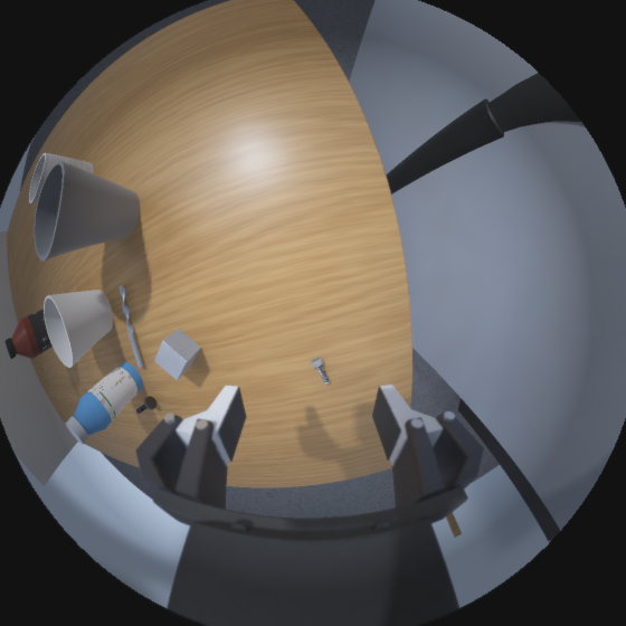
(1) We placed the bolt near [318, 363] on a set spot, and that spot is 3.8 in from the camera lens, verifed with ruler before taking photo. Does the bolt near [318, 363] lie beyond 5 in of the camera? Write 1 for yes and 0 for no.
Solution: 0
